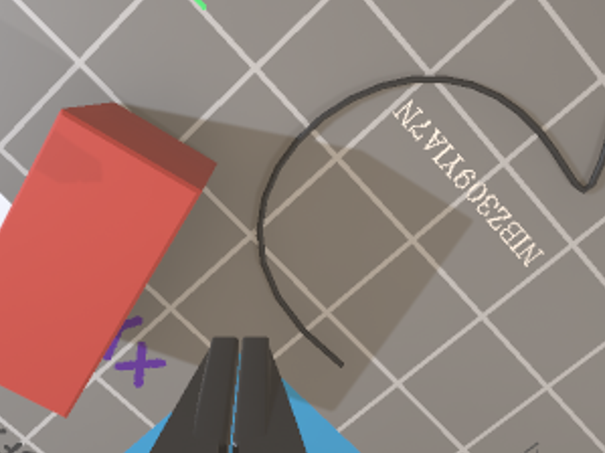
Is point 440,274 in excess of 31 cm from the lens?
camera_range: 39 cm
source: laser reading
Yes.
